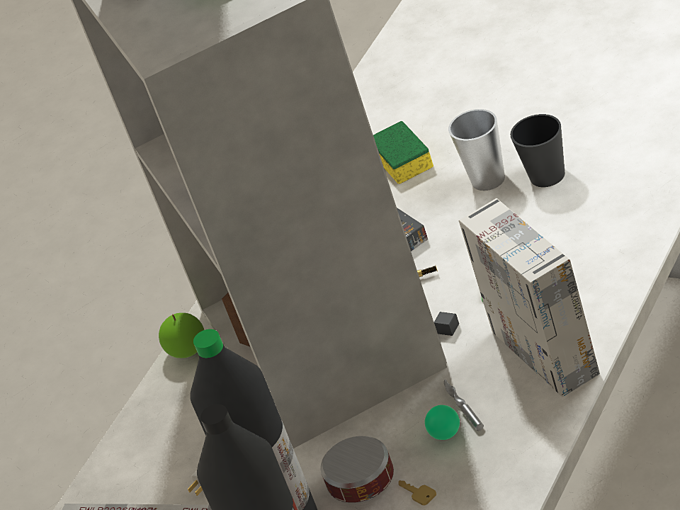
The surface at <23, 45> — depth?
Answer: 5.39 meters
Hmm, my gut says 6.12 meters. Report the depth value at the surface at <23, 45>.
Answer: 5.39 meters
